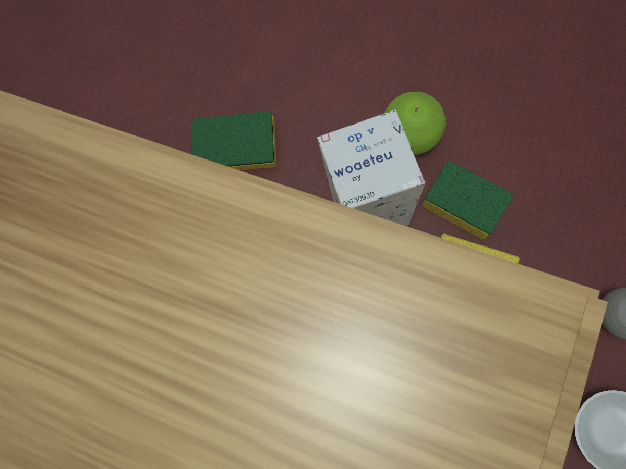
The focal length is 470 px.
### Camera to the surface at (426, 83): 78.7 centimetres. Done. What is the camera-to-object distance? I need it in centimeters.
Depth: 78.7 centimetres.

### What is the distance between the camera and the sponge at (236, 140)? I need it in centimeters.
It's 77.1 centimetres away.

